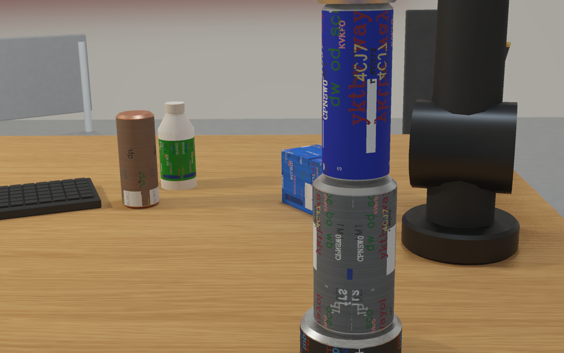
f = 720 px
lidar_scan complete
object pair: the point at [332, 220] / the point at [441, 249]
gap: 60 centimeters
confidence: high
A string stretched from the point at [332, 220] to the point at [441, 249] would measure 60 centimeters.
